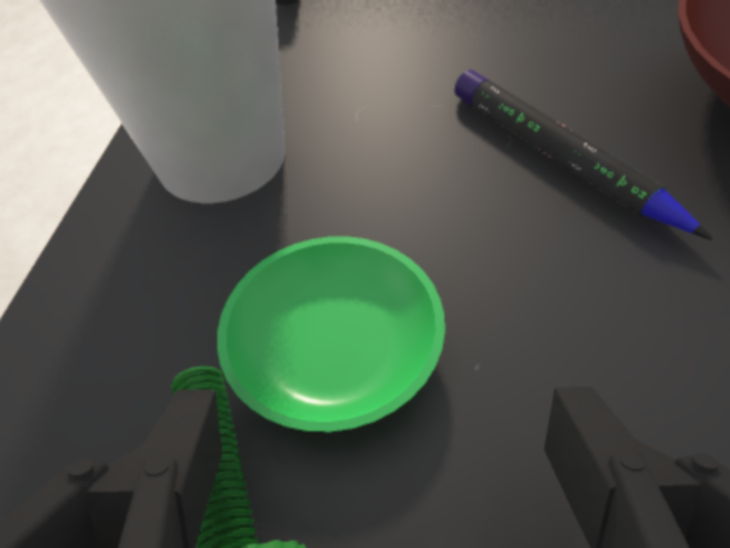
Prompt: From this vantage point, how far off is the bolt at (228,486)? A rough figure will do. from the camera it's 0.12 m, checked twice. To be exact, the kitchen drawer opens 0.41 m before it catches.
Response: Measured from the camera, the bolt at (228,486) is 0.12 m away.

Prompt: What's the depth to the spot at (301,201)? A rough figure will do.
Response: The scene depth at the spot at (301,201) is 0.2 m.

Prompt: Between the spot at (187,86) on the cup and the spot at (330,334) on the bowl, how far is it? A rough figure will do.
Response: The vector from the spot at (330,334) on the bowl to the spot at (187,86) on the cup has a length of 0.08 m.

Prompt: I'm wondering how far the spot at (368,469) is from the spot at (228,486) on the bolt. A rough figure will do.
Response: The spot at (228,486) on the bolt and the spot at (368,469) are 0.03 m apart.

